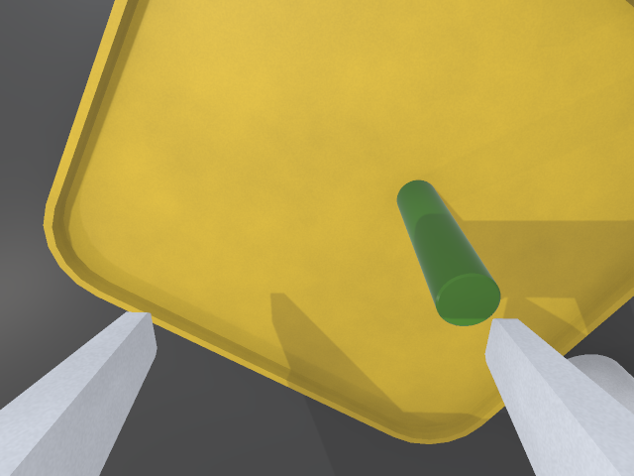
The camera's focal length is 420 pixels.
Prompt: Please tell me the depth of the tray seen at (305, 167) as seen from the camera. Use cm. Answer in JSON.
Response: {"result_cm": 18}

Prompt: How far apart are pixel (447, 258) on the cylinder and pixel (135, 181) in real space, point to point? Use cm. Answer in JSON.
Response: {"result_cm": 14}

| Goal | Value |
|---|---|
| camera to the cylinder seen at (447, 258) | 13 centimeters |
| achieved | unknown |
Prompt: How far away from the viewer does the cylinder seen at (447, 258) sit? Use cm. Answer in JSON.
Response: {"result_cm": 12}

